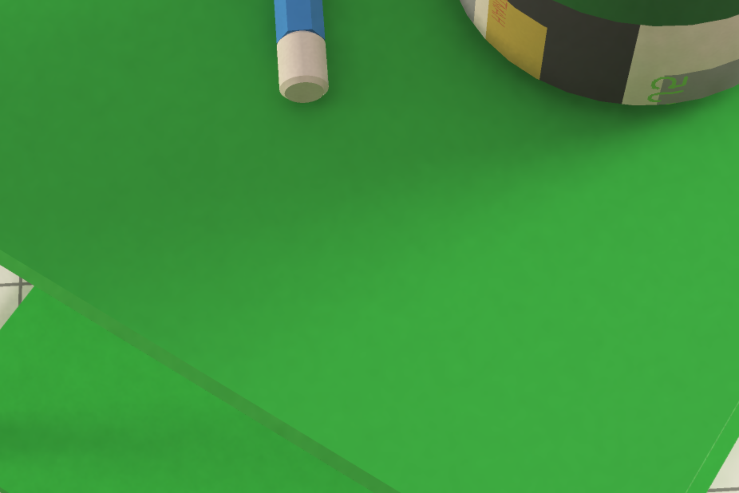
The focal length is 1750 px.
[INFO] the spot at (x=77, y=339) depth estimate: 0.626 metres
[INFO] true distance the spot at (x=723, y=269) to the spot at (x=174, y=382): 0.309 metres
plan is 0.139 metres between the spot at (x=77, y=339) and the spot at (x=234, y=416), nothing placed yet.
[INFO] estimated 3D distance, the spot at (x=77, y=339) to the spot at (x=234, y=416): 0.065 metres
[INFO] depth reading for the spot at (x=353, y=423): 0.333 metres
